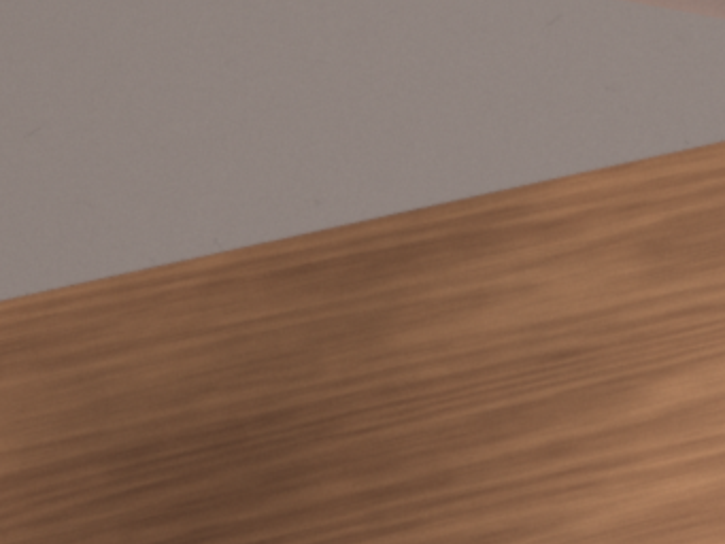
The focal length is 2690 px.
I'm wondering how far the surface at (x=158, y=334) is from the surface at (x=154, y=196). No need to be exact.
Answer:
100 cm
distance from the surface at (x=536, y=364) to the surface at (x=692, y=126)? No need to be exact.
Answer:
107 cm
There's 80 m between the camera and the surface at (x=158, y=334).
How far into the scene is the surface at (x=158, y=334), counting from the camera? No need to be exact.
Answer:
80 m can't be right. It looks like about 80 cm.
